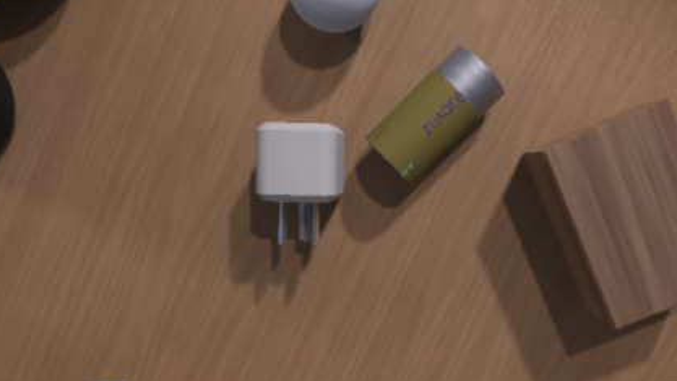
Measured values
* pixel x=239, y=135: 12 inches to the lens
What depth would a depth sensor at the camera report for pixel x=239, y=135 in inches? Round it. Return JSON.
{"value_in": 12}
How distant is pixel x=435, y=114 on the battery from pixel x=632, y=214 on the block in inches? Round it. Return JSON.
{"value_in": 4}
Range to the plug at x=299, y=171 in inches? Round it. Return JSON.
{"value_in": 10}
